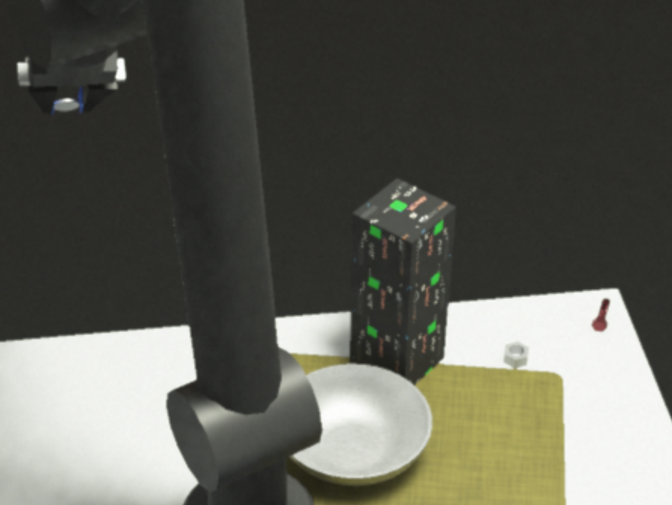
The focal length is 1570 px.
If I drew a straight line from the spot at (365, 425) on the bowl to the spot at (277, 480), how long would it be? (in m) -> Looks like 0.21 m.
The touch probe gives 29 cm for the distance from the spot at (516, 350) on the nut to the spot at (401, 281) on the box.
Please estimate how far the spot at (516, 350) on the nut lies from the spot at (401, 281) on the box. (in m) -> You said it's 0.29 m.
